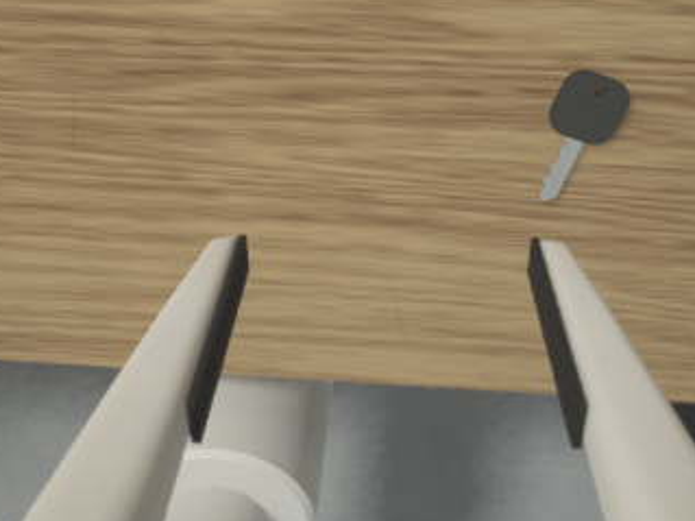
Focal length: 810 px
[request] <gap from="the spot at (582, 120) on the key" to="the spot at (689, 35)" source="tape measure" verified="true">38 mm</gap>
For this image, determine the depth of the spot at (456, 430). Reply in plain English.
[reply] The depth at the spot at (456, 430) is 582 mm.
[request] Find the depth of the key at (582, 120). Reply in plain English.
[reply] The distance from the camera to the key at (582, 120) is 238 mm.
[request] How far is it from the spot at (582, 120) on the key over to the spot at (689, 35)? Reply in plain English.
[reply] A straight line from the spot at (582, 120) on the key to the spot at (689, 35) would be 38 mm long.
